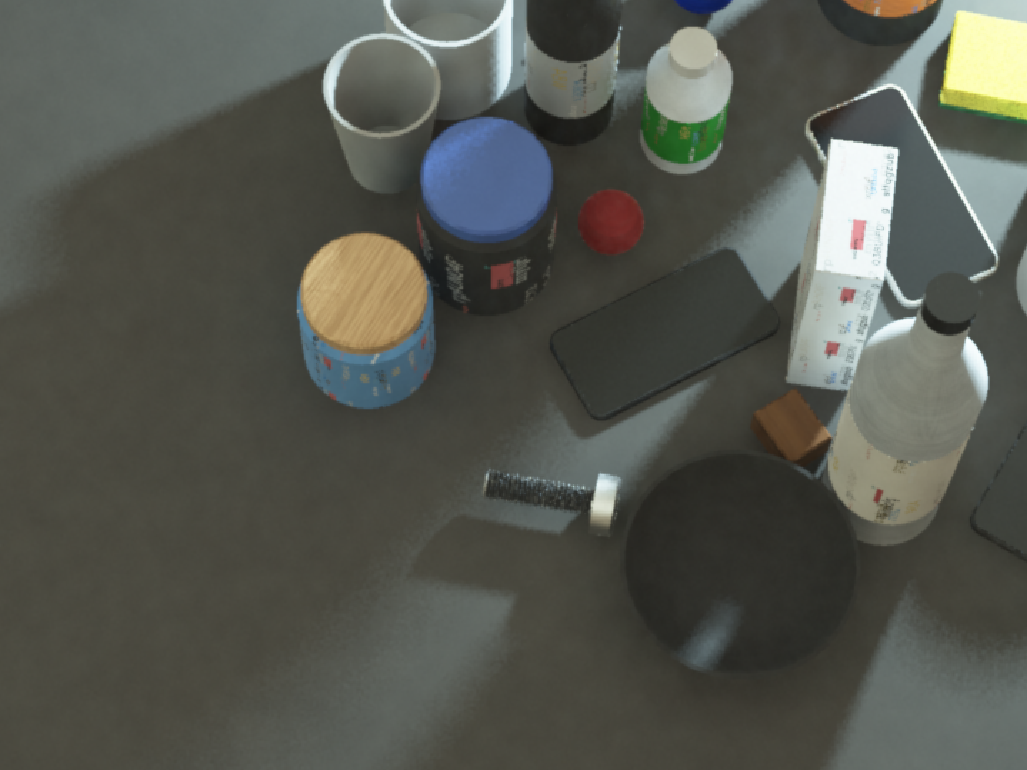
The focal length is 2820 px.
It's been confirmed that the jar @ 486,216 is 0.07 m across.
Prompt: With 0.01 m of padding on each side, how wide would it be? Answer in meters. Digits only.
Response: 0.09

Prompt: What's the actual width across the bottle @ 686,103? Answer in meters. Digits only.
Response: 0.04

